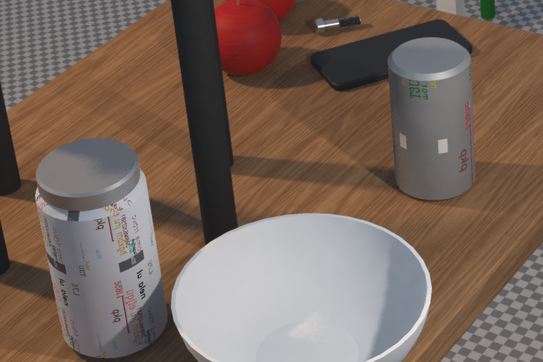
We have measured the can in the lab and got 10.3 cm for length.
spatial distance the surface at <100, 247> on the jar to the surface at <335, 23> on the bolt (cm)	39.5
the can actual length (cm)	10.3
